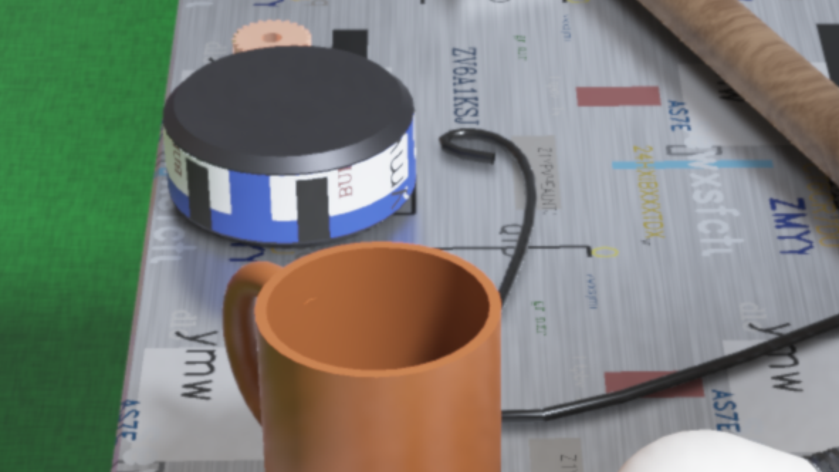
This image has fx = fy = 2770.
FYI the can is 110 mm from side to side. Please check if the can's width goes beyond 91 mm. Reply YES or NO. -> YES
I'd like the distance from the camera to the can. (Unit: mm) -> 1202 mm from the camera.
